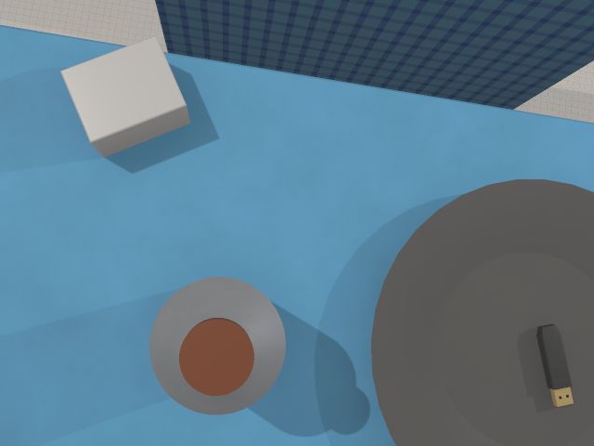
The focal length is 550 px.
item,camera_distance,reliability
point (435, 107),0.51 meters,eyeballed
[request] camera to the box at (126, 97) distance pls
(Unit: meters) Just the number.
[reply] 0.335
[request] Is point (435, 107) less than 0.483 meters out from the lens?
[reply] Yes
